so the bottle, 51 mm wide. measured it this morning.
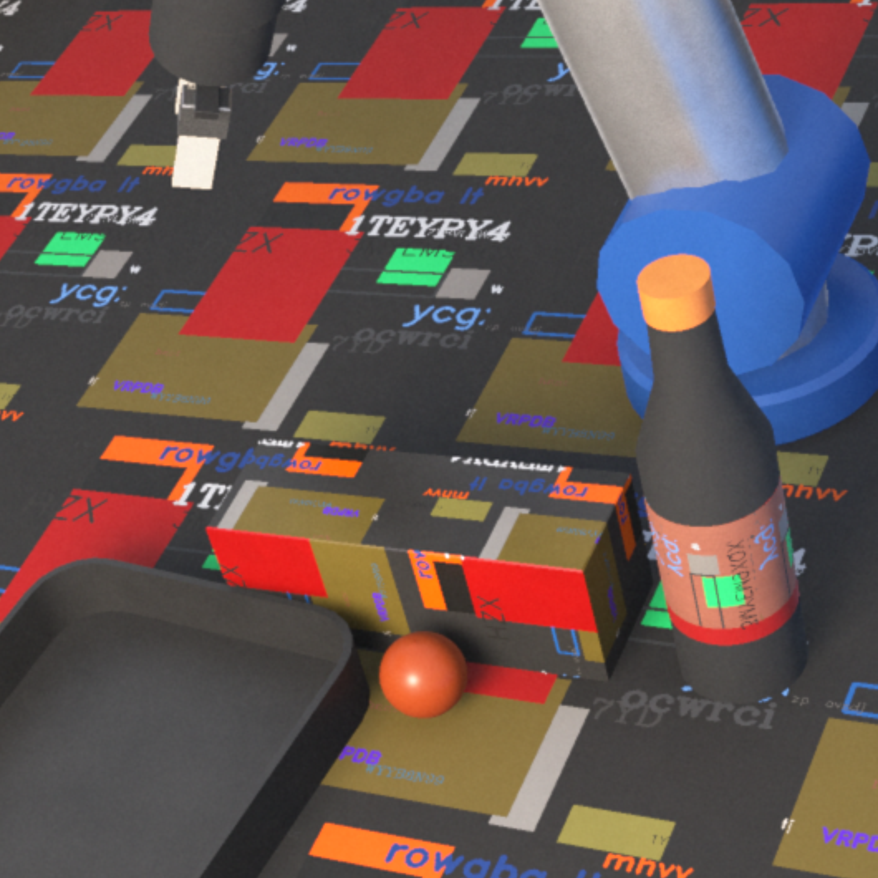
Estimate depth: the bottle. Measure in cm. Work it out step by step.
Real span ≈ 5.1 cm, as given
Opposite edges: (643, 490), (779, 467)
Span in the image = √((779 - 643)² + (490 - 467)²) = 138 px
Focal length ≈ 2410 px
Depth = focal length × real span / span in the image = 2410 × 5.1 / 138 = 89.1 cm
